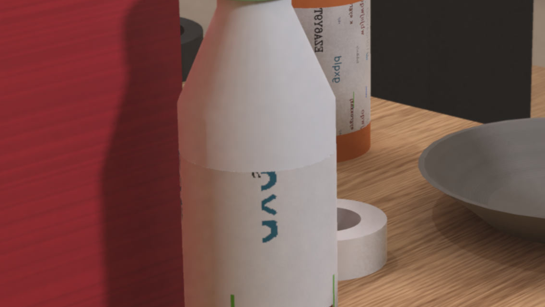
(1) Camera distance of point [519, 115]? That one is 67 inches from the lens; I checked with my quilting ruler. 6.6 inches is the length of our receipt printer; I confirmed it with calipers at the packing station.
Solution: 67 inches.
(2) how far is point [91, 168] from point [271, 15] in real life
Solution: Around 2.8 inches.
